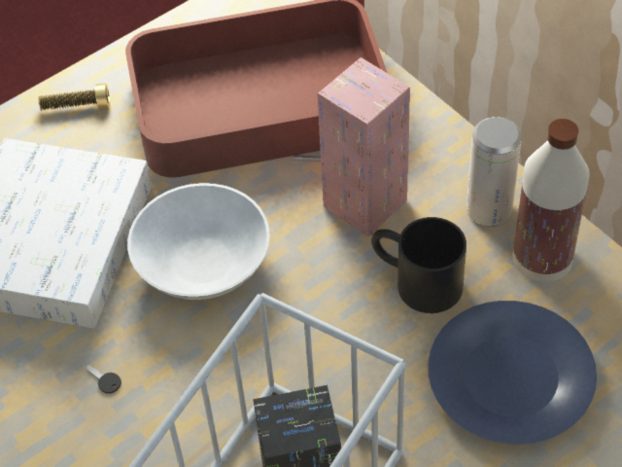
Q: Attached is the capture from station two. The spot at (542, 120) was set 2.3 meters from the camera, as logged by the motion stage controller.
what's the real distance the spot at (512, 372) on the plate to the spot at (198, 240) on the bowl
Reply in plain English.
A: I get 0.49 meters.
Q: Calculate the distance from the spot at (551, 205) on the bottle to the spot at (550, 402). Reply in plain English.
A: Straight line: 0.26 meters.
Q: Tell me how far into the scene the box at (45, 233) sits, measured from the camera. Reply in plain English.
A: 1.87 meters from the camera.
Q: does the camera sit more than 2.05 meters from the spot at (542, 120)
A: Yes
